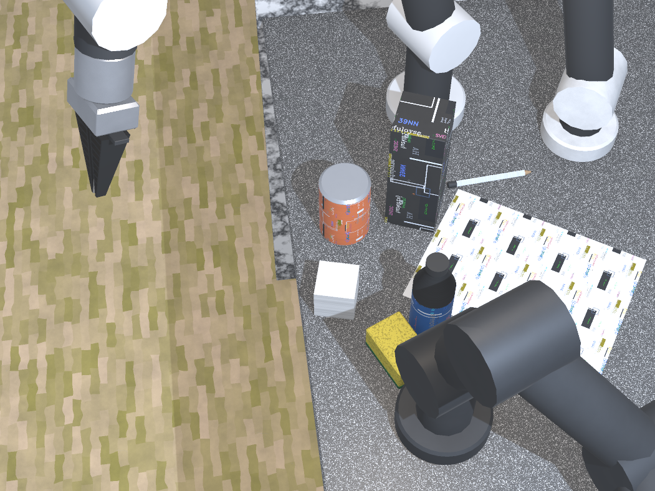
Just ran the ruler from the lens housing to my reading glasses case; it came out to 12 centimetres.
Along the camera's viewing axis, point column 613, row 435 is 126 centimetres out.
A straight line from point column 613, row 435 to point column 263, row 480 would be 122 centimetres long.
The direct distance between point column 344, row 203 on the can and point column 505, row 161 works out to 32 centimetres.
